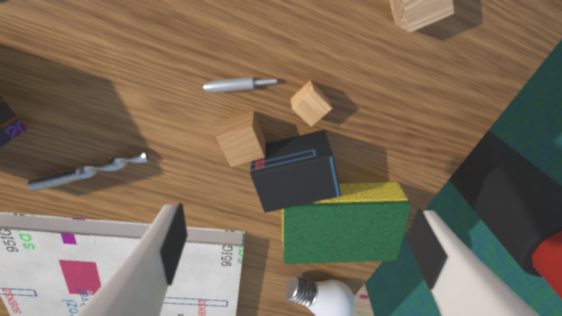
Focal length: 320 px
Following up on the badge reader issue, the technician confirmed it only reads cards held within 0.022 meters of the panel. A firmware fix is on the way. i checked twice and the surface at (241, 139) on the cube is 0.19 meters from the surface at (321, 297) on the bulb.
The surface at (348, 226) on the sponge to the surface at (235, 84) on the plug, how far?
0.145 meters

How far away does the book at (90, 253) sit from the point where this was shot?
0.288 meters

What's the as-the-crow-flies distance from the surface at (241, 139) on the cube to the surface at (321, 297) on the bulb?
0.19 meters

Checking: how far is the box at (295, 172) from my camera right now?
0.223 meters

